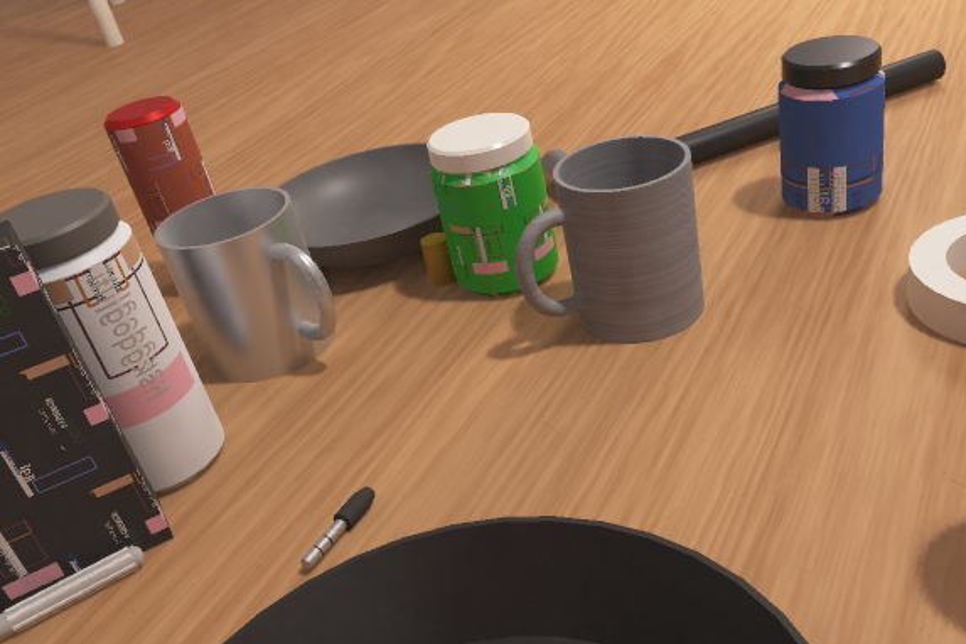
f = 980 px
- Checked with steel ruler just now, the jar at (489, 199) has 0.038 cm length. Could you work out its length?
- About 11.4 cm, going by the photo. Is 0.038 cm a typo?
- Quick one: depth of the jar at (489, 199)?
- About 59.7 cm.
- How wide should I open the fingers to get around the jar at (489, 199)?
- About 6.7 cm.
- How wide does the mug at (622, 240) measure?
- About 10.2 cm.
